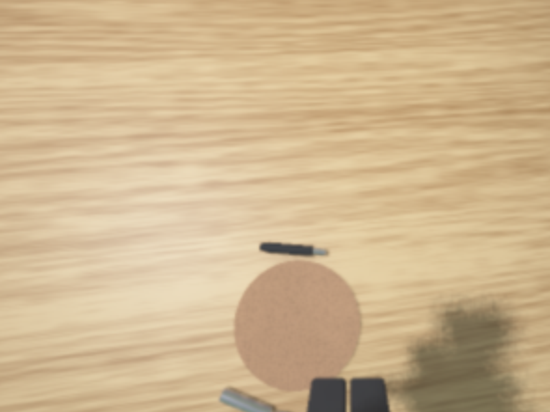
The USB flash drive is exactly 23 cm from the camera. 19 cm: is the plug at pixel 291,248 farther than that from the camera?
Yes.
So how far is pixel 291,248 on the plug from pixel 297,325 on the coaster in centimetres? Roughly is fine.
6
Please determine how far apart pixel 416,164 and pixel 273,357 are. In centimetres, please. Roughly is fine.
19
